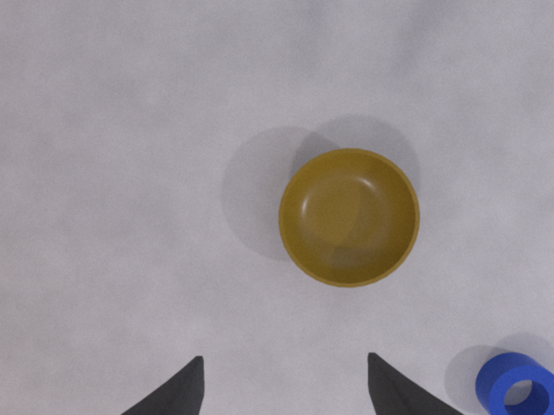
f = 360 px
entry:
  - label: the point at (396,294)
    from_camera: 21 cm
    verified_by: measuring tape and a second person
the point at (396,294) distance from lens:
21 cm
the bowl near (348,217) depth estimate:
20.3 cm
